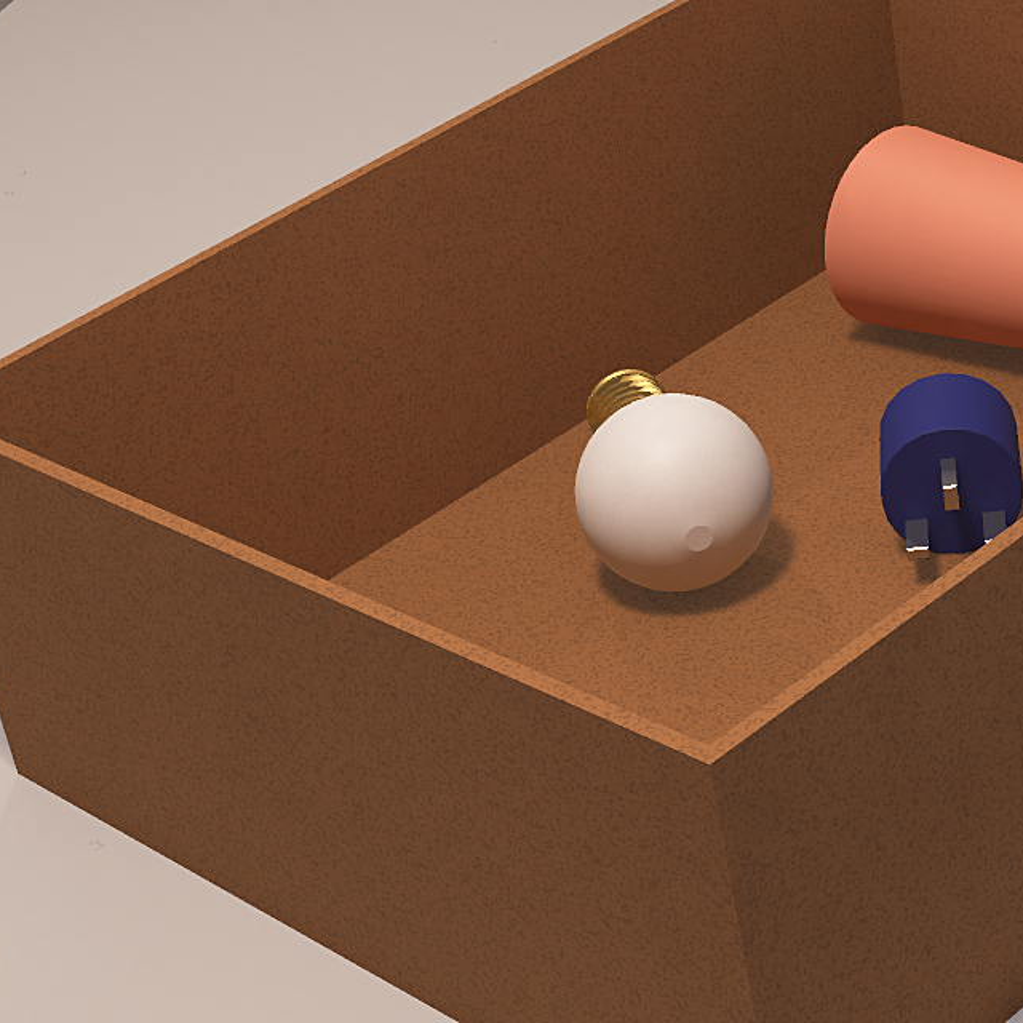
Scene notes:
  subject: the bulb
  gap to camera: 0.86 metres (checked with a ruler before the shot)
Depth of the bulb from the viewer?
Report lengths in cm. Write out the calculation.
Distance = 86.0 cm, as given
Answer: 86.0 cm
